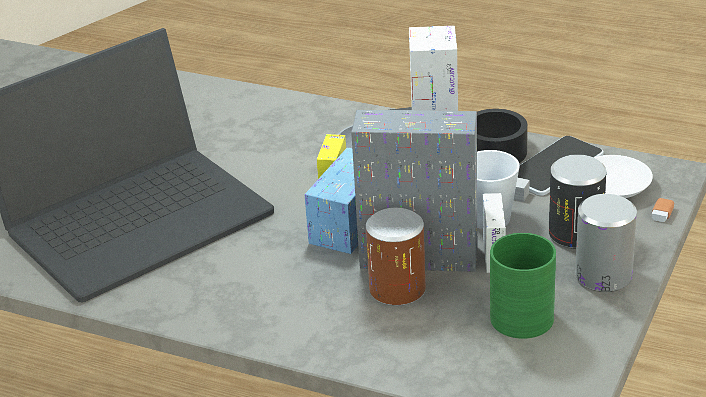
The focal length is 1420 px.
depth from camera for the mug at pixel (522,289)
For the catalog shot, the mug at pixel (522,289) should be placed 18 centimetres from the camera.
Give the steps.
Actual span ≈ 13.2 cm
Edge pixels: (523, 233), (523, 338)
Apparent span = 338 − 233 = 105 px
Distance from the camera = focal length × actual span / apparent span = 1420 × 13.2 / 105 = 178.5 cm
